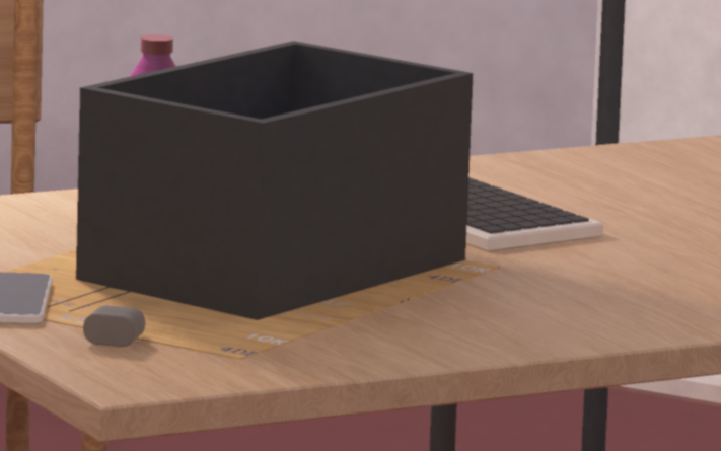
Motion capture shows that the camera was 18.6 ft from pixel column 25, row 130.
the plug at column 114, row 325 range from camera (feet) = 13.2
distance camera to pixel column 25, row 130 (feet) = 18.6
